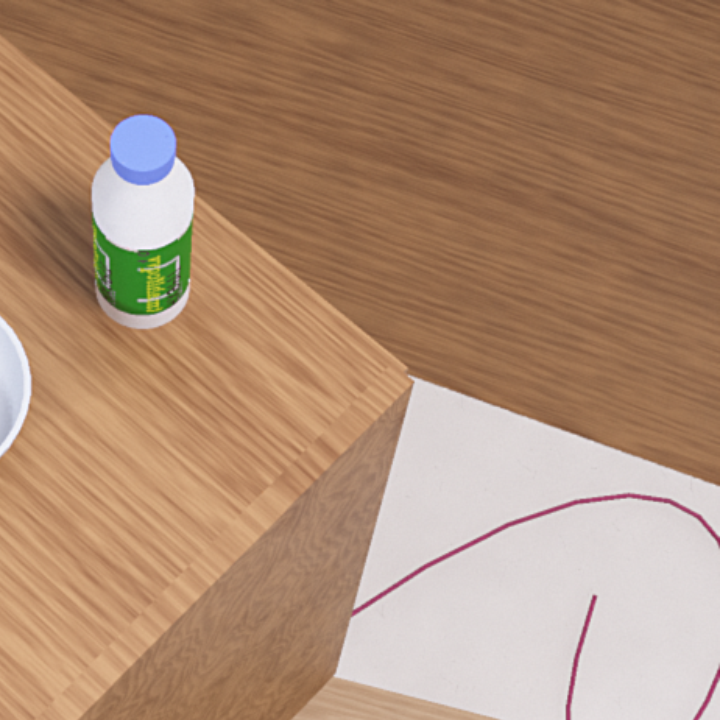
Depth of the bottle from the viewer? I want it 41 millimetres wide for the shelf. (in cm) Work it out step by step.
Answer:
Physical span: about 4.7 cm
Edges: (94, 222), (192, 222)
Span in pixels = 192 - 94 = 98 px
Focal length: about 2220 px
Distance = focal length * physical span / span in pixels = 2220 * 4.7 / 98 = 106.5 cm
